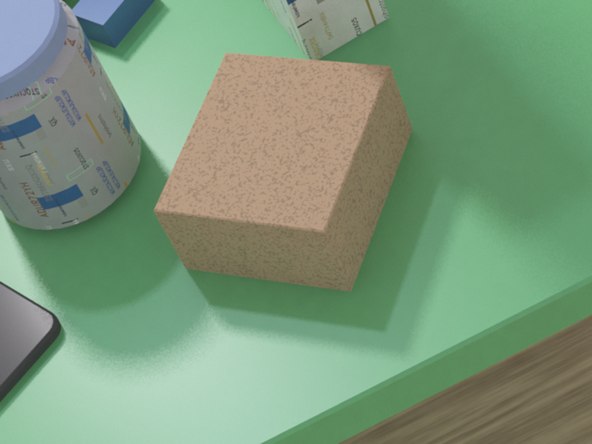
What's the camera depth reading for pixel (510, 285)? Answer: about 0.9 m
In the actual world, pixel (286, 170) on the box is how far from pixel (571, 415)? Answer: about 0.94 m
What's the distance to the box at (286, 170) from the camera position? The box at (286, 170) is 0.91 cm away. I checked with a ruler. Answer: Roughly 0.91 m. The 0.91 cm figure must have the wrong number or unit.
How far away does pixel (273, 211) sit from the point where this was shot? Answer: about 0.9 m
